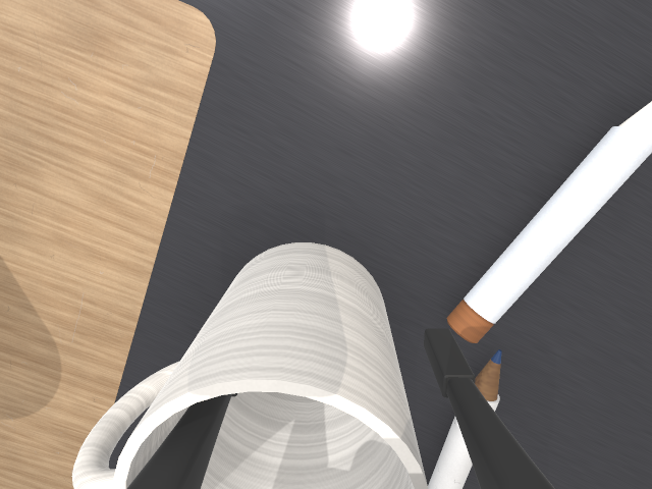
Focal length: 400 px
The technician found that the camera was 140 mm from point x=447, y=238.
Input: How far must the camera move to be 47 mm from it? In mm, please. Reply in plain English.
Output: That would be 93 mm.
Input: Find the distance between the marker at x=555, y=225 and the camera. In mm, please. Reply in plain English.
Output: The marker at x=555, y=225 has a depth from the camera of 125 mm.
